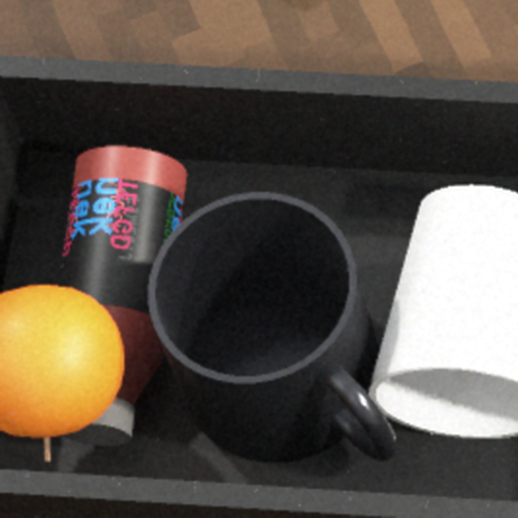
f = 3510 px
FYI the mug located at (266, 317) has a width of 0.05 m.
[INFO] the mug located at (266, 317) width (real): 0.05 m.
